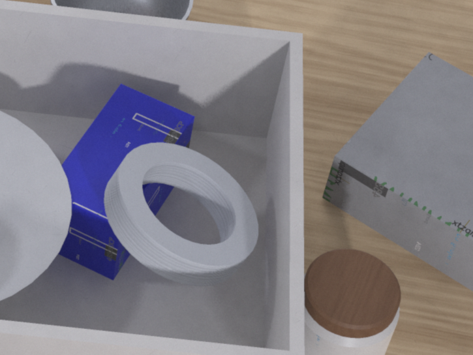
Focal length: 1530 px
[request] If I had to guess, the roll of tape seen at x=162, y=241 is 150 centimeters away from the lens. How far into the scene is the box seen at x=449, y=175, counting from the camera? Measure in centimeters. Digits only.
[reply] 119.3
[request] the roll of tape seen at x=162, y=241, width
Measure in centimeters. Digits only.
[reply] 11.1
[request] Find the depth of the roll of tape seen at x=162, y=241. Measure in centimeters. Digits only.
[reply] 105.9
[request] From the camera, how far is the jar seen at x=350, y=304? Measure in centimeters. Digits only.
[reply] 105.6
